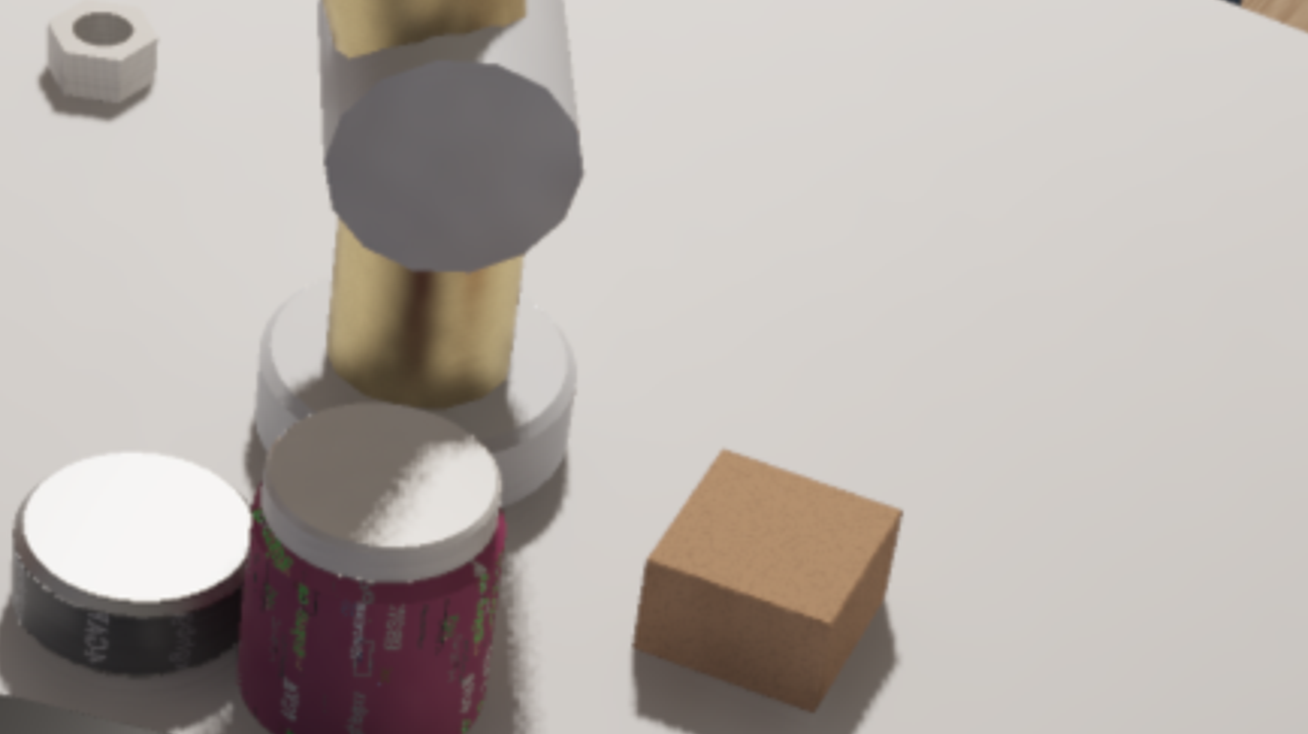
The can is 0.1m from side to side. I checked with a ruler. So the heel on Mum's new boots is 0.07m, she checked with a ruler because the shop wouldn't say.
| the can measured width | 0.1m |
